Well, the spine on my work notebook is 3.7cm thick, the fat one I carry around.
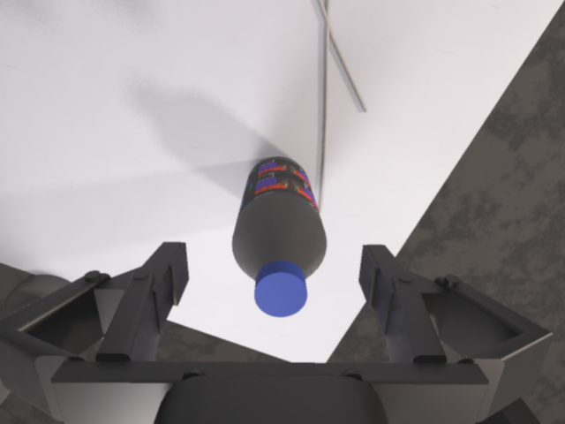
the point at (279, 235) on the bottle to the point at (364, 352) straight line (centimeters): 131.8
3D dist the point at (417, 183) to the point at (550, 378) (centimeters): 162.3
